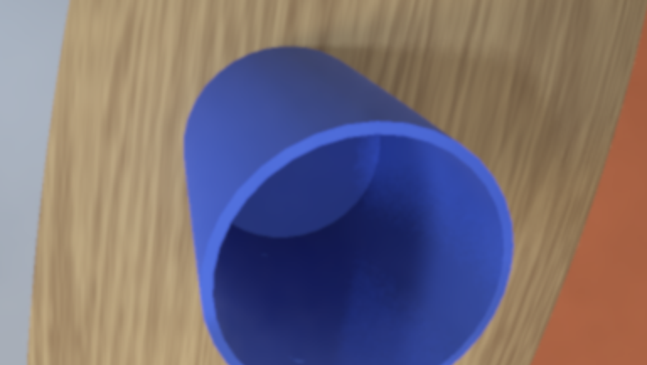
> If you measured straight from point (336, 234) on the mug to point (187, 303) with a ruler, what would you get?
About 3 inches
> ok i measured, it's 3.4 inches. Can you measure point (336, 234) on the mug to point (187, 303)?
3.4 inches
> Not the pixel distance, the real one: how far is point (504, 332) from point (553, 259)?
About 2.1 inches
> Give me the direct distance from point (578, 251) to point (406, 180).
About 47.5 inches
